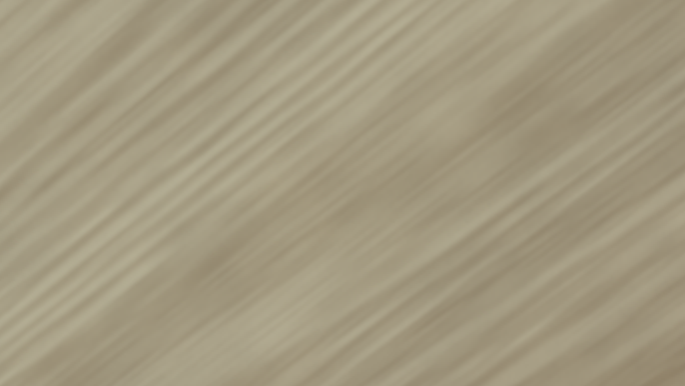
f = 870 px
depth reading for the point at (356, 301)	253 millimeters
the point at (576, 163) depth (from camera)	242 millimeters
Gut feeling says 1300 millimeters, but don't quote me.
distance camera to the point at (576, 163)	242 millimeters
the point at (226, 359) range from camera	258 millimeters
